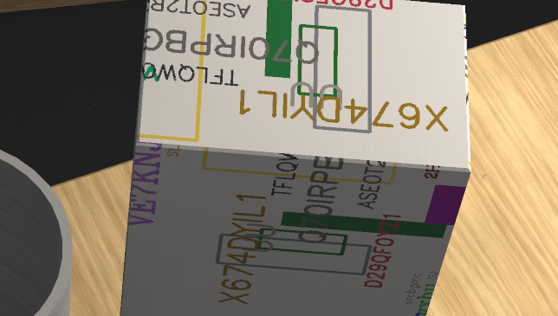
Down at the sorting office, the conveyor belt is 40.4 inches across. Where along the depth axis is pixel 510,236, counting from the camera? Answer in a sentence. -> The distance from the camera to pixel 510,236 is 31.2 inches.
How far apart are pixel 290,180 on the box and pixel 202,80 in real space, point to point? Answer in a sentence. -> Taking depth into account, pixel 290,180 on the box and pixel 202,80 are 1.5 inches apart.
